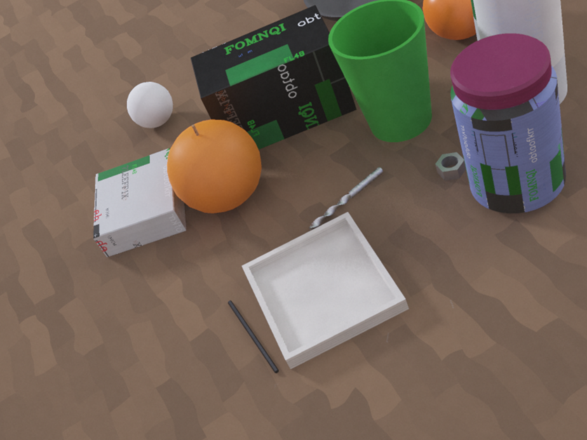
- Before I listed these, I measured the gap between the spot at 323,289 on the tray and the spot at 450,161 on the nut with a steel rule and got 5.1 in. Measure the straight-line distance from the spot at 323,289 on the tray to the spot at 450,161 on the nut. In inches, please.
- 5.1 in.
